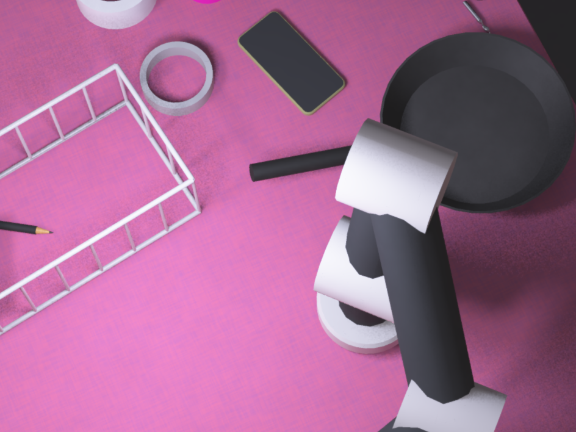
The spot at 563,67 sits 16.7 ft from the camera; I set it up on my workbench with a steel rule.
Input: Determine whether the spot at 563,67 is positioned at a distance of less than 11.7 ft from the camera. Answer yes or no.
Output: no
